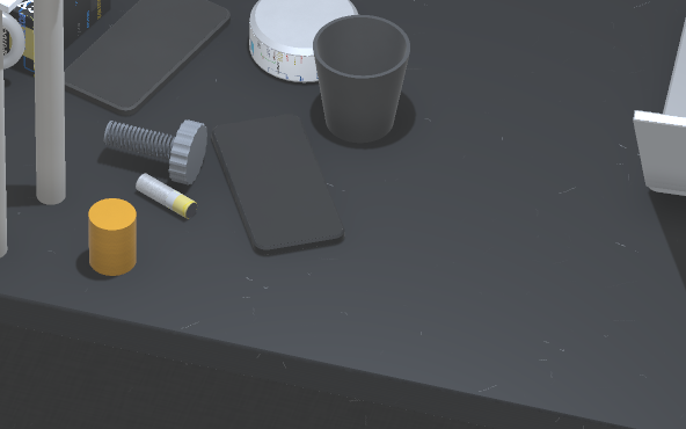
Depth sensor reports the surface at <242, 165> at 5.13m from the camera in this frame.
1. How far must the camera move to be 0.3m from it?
4.83m
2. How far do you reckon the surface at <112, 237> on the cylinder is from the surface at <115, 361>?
roughly 0.86m
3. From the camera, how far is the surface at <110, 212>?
roughly 5.03m
